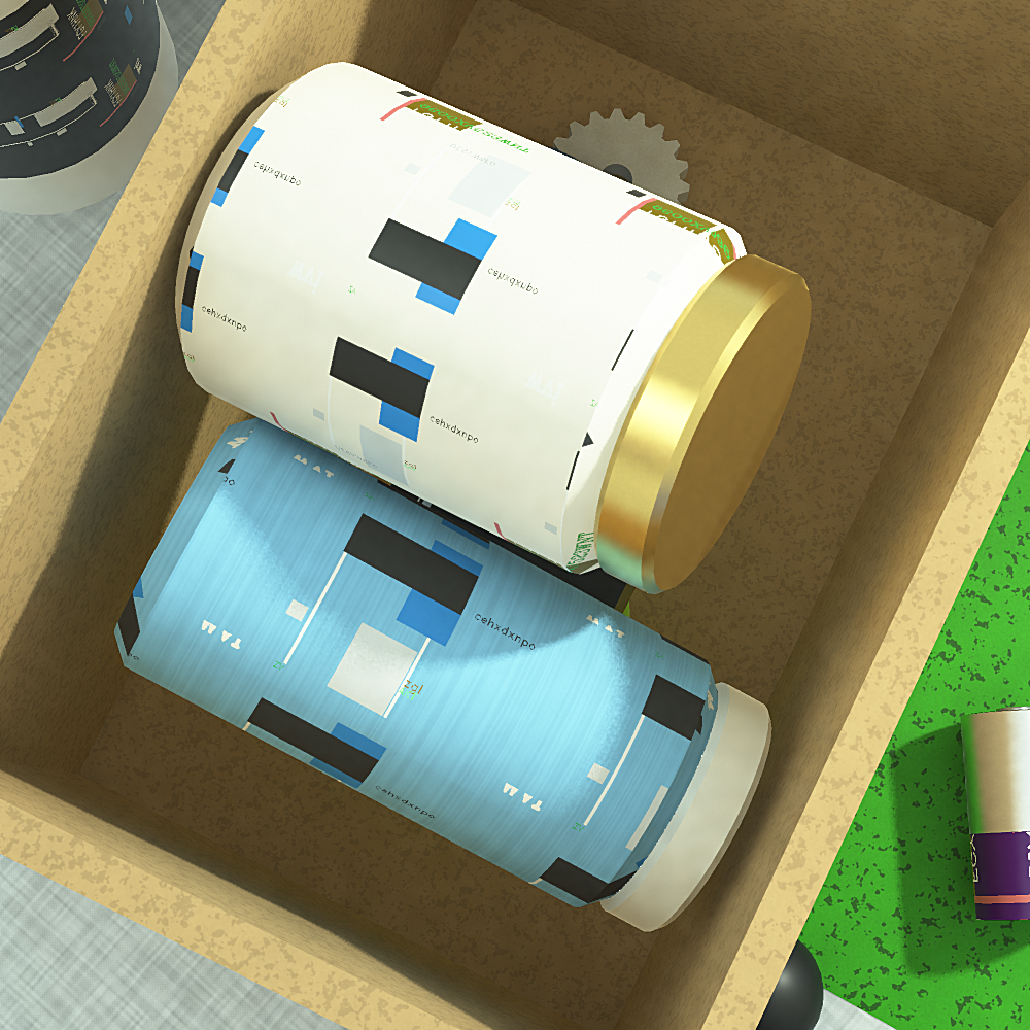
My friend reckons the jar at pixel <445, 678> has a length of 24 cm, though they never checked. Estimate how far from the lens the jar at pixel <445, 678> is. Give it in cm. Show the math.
Actual span ≈ 14.9 cm
Edges: (167, 527), (735, 831)
Span in pixels = √((735 - 167)² + (831 - 527)²) = 644 px
Focal length ≈ 2260 px
Distance from the camera = focal length · actual span / span in pixels = 2260 · 14.9 / 644 = 52.3 cm
